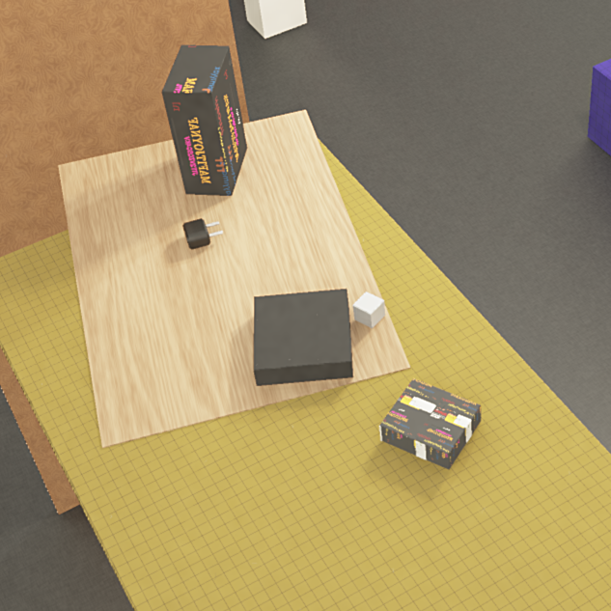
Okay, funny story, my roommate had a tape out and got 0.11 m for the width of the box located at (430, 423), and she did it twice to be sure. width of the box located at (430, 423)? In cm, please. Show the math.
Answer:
Real span = 11.0 cm (given)
No estimate is needed, so the answer is 11.0 cm.
